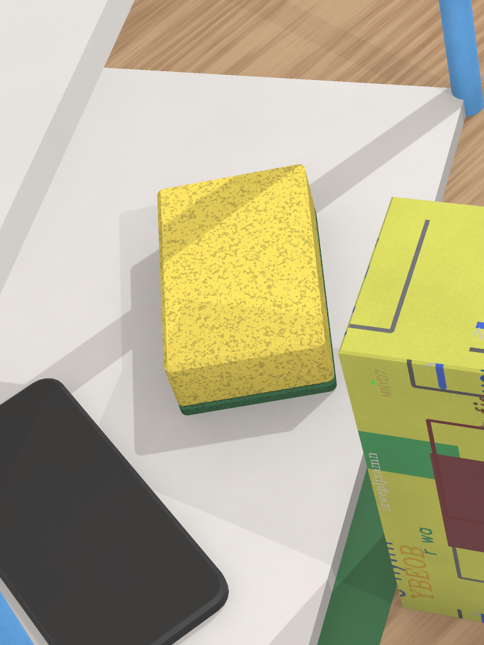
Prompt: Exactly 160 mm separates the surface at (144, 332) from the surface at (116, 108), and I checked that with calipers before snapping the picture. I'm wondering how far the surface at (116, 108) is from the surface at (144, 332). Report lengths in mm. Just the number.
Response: 160

